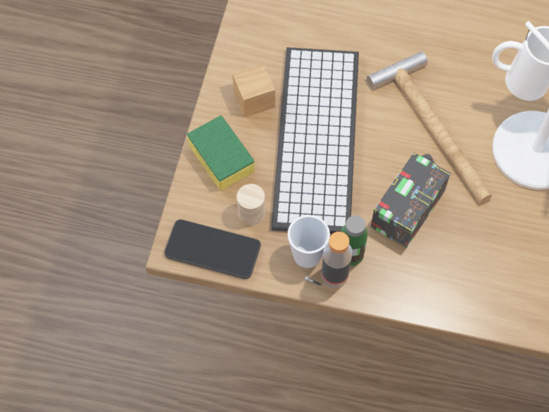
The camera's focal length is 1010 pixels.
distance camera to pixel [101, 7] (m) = 2.91
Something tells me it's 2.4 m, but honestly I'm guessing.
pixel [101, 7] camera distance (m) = 2.91
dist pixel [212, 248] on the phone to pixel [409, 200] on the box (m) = 0.33
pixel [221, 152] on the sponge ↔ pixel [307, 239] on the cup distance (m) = 0.21
